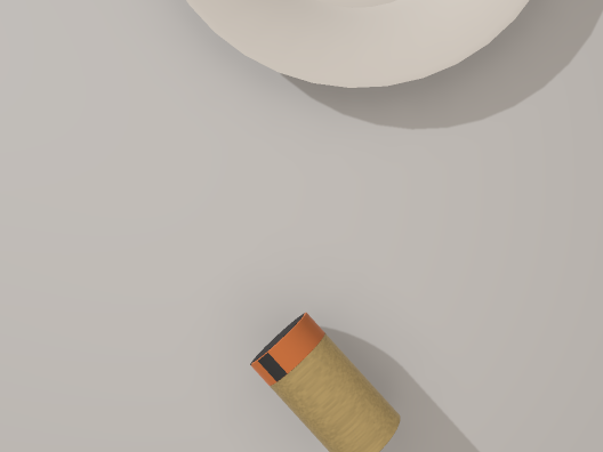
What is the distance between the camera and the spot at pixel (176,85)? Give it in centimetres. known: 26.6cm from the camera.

26.6 centimeters

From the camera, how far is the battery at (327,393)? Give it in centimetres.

22.7 centimeters

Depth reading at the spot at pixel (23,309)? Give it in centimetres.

26.4 centimeters

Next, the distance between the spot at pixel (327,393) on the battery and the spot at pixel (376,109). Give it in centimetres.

13 centimeters

